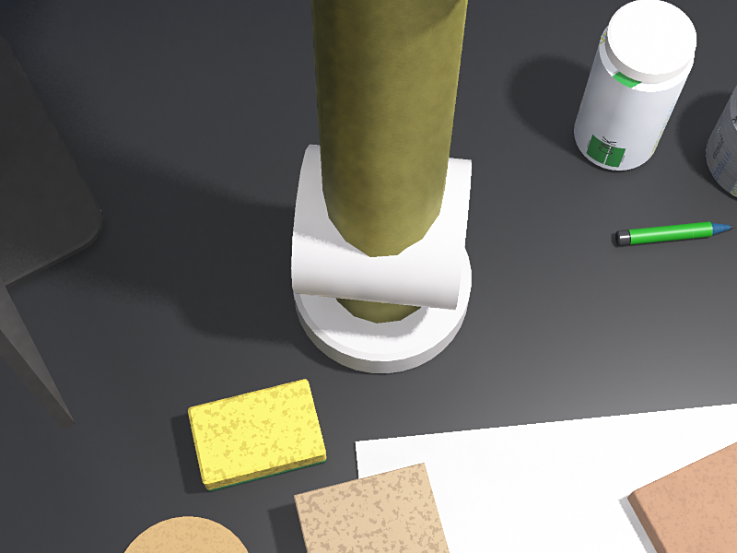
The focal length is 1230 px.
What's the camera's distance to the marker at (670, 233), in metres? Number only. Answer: 0.914
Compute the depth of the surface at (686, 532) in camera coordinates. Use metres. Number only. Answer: 0.813
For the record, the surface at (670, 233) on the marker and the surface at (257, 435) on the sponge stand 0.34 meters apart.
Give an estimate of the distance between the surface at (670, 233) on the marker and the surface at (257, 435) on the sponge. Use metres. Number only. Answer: 0.34
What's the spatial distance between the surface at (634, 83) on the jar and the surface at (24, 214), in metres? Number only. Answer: 0.455
